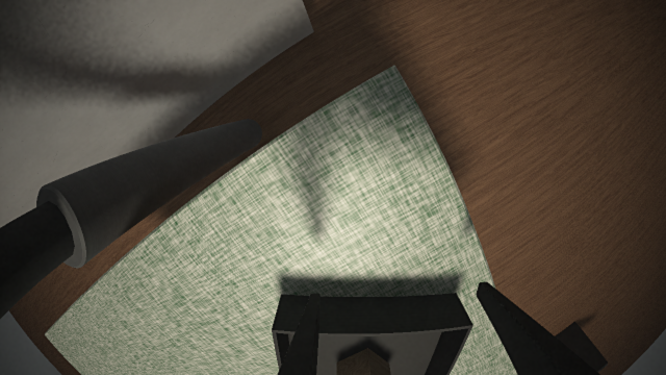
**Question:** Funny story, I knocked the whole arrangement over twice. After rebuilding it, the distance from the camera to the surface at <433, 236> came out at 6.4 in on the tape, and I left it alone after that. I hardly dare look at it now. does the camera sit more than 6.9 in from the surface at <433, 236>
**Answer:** no

